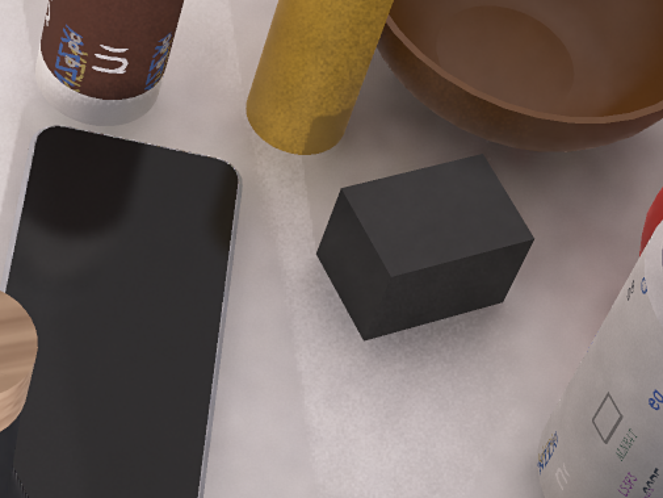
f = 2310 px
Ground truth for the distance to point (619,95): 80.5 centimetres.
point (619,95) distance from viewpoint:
80.5 centimetres
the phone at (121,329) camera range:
69.9 centimetres
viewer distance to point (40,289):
70.1 centimetres
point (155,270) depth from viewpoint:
71.5 centimetres
